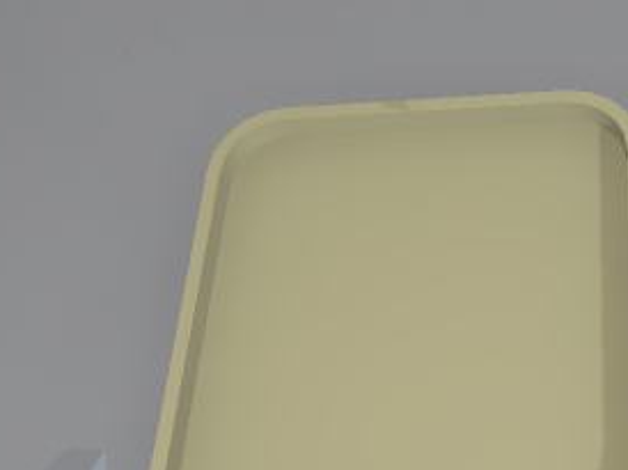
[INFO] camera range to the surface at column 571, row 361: 9.6 in.
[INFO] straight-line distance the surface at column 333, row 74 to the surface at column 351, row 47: 0.4 in.
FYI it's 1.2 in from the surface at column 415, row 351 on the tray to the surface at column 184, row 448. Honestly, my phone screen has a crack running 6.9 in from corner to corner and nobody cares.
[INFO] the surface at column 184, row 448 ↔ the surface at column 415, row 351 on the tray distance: 1.2 in.
